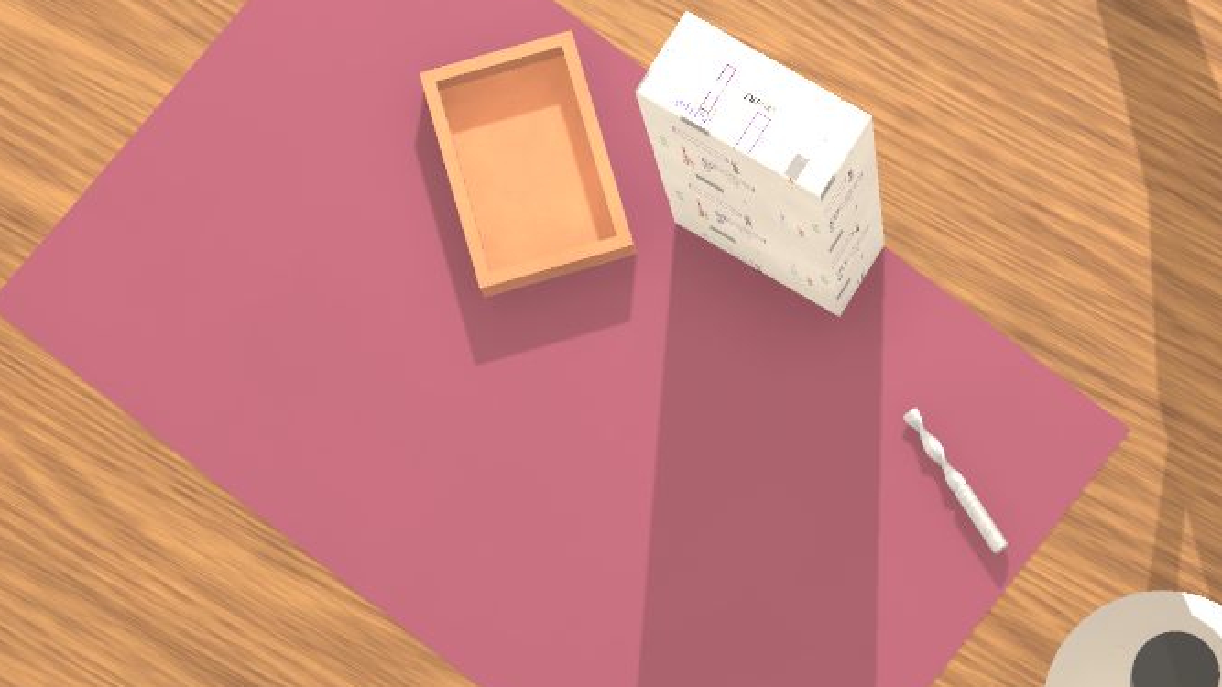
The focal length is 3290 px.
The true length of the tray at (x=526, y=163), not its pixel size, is 0.11 m.
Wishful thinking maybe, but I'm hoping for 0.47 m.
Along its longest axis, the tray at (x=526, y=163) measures 0.11 m.
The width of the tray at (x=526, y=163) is 0.07 m.
